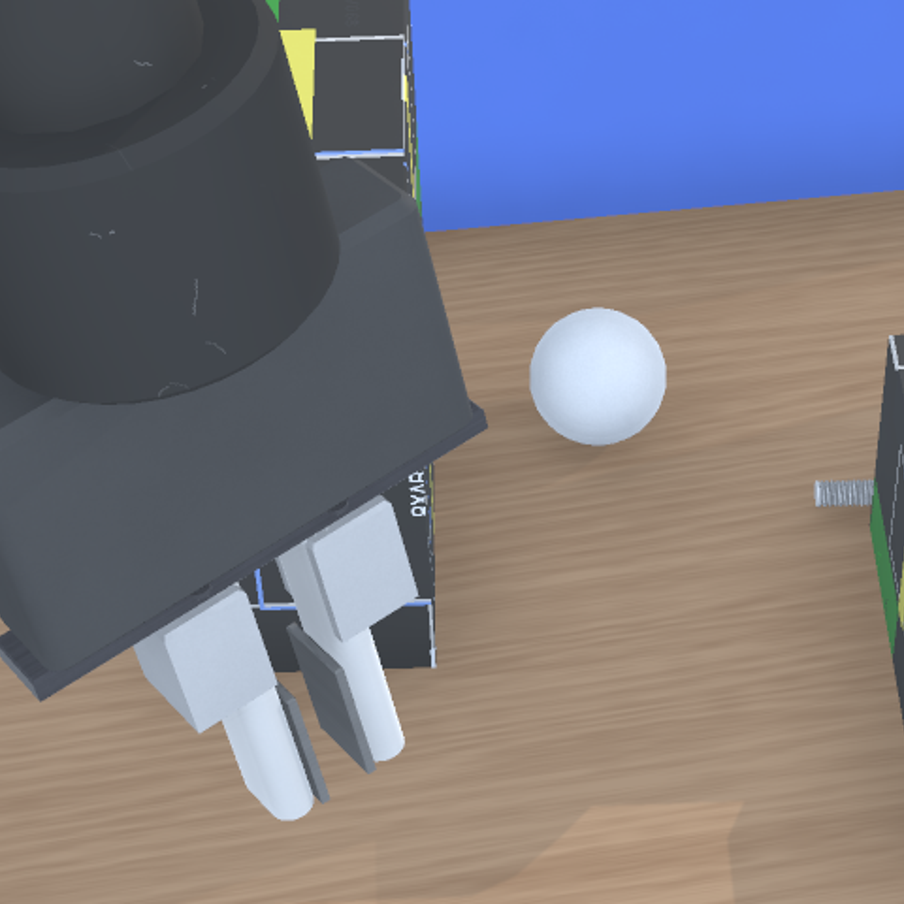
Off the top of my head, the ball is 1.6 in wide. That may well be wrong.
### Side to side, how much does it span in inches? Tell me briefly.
The ball measures 1.5 in across.

